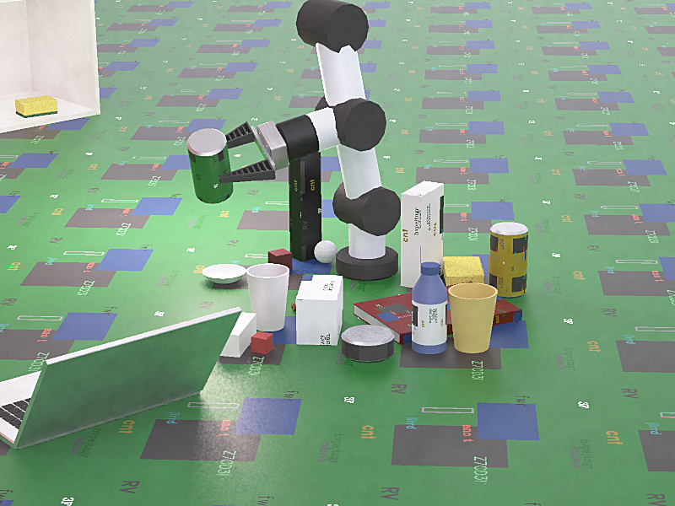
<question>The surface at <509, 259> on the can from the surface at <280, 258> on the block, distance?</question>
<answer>0.43 metres</answer>
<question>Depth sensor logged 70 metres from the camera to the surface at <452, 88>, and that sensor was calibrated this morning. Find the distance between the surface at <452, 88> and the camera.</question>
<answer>It looks closer to 4.41 metres, so I'd double-check that 70 metres.</answer>
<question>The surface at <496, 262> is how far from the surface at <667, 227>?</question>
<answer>0.55 metres</answer>
